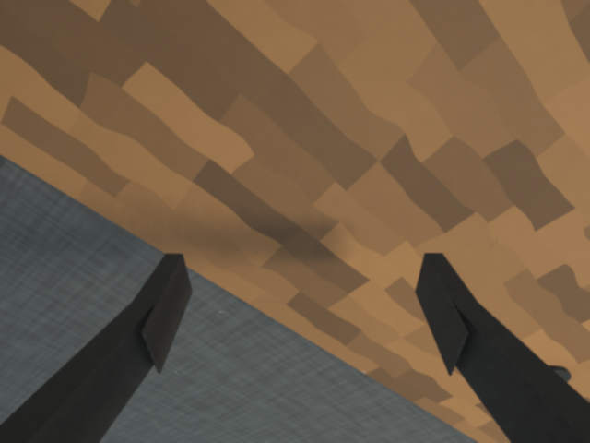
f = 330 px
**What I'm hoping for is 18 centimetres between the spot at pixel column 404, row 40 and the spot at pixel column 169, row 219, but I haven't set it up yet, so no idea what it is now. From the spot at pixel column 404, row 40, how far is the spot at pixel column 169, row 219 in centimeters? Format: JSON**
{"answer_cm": 11}

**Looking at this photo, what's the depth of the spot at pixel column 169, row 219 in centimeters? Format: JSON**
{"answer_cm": 14}

